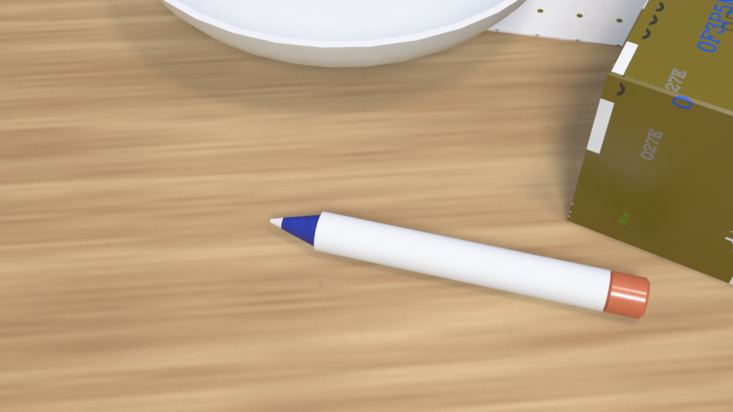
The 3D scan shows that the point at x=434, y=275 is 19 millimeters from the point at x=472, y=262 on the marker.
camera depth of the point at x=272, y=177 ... 430 millimeters
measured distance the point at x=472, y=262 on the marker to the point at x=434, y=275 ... 19 millimeters
